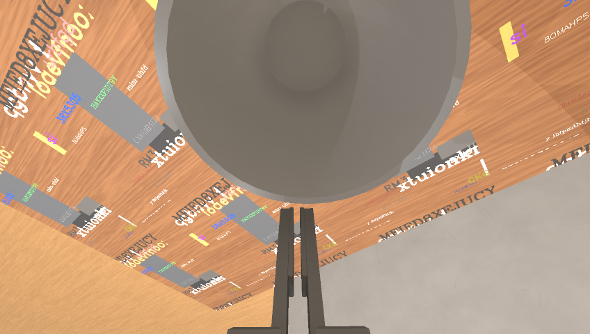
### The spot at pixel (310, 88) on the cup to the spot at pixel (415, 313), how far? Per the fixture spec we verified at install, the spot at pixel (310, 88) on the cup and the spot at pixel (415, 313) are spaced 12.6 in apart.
12.6 in

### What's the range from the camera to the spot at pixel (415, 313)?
Depth: 11.7 in.

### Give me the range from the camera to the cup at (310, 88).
6 in from the camera.

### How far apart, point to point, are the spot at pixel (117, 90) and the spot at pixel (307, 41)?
Straight line: 5.4 in.

